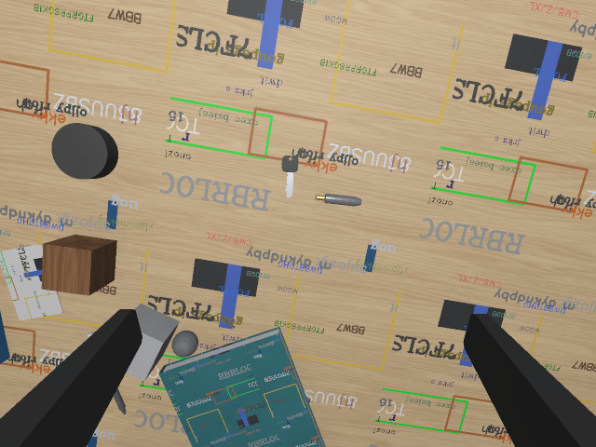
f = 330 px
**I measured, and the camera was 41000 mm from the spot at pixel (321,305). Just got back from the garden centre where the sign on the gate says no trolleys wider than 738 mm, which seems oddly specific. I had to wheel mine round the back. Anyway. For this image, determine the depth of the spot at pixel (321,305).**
It looks closer to 394 mm, so I'd double-check that 41000 mm.

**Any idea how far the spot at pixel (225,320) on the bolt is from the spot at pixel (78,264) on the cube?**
166 mm

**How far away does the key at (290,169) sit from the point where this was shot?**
365 mm

